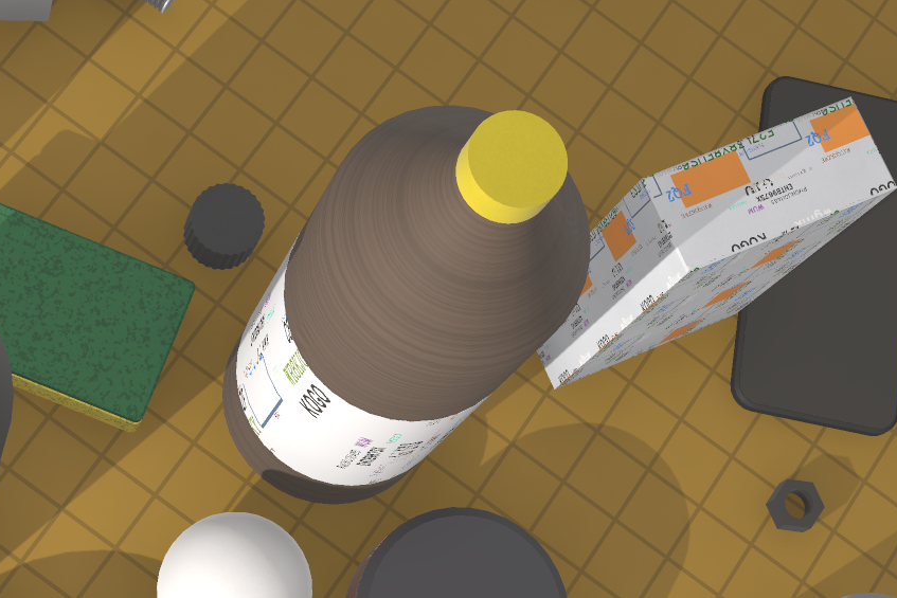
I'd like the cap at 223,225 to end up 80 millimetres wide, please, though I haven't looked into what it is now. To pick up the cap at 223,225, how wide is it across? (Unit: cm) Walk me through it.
Distance ≈ 102.0 cm
Opposite edges: (191, 210), (256, 242)
Span in pixels = √((256 - 191)² + (242 - 210)²) = 72 px
Focal length ≈ 2540 px
Actual span = distance × span in pixels / focal length = 102.0 × 72 / 2540 = 2.9 cm
